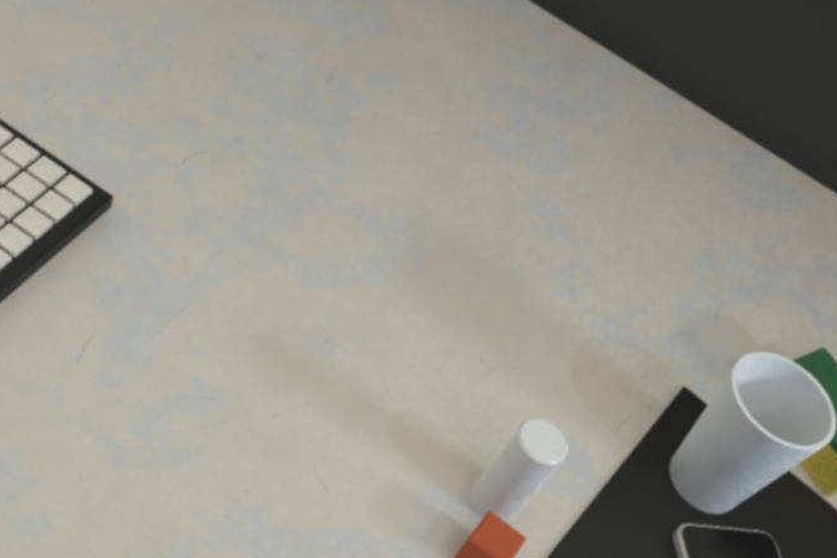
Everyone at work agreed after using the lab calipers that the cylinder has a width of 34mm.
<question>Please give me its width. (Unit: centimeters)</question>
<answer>3.4cm</answer>
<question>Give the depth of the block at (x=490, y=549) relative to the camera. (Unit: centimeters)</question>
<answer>86cm</answer>
